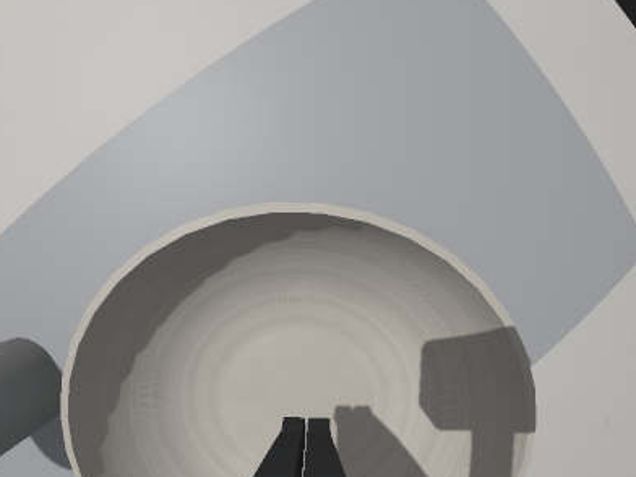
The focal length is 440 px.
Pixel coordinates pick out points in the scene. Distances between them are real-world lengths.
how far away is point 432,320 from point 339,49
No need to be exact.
12 centimeters
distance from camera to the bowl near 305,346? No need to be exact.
18 centimeters
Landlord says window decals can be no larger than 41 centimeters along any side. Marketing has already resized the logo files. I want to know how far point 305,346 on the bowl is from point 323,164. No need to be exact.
8 centimeters
